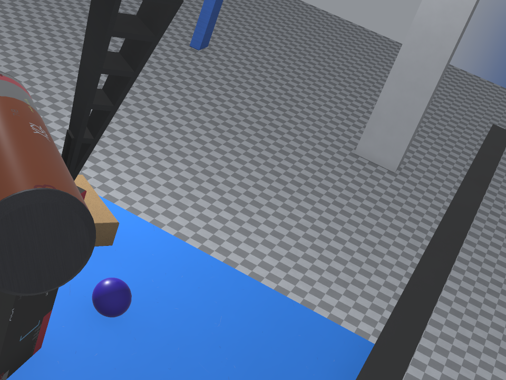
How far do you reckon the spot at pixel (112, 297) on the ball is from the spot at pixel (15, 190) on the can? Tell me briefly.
~20.4in
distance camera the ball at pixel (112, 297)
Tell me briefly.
34in.
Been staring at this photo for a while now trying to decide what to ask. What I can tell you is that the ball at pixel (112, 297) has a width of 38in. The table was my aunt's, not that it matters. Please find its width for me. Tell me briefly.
That 38in doesn't fit this picture. I'd estimate 1.5in.
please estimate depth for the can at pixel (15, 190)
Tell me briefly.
The can at pixel (15, 190) sits about 14in away.
